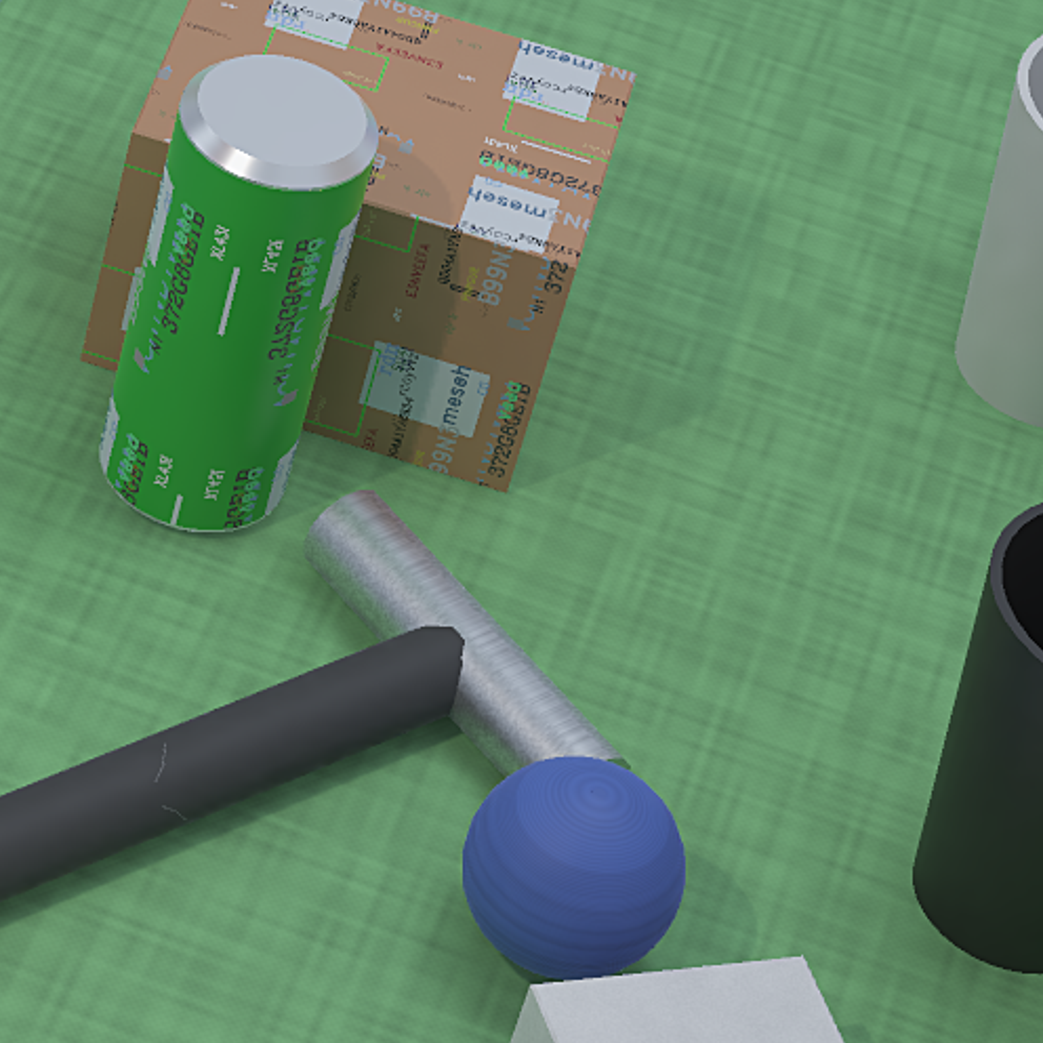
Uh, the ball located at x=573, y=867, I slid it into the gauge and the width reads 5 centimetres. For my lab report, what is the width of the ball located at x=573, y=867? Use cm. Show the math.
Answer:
Actual size ~ 5.0 cm (from the question)
No estimate is needed, so the answer is 5.0 cm.
